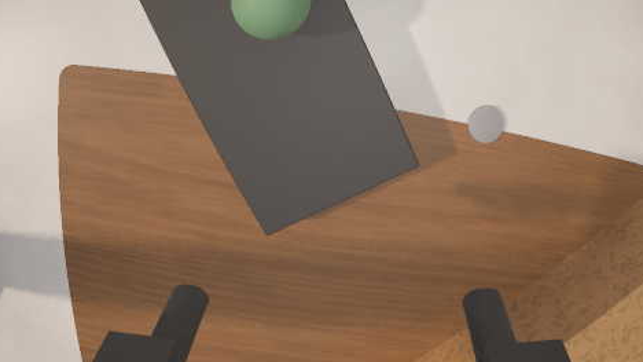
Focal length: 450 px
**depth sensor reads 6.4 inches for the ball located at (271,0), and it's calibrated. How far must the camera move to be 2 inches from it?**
4.4 inches

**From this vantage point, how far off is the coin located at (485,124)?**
approximately 9.2 inches

